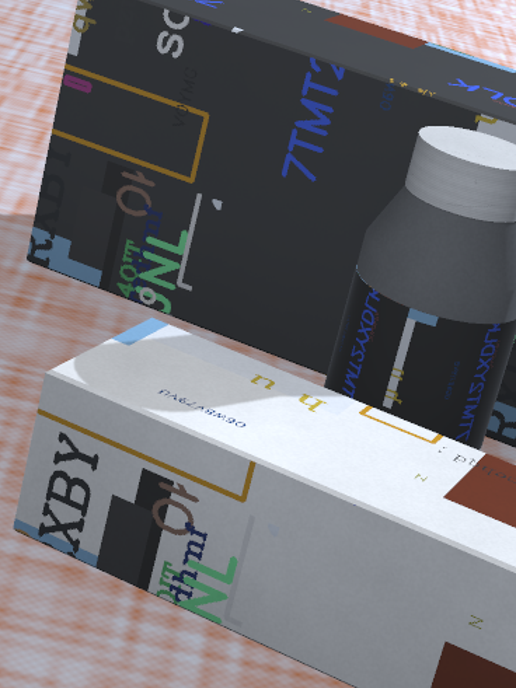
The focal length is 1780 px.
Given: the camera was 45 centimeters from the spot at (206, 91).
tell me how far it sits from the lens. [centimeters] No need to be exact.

45

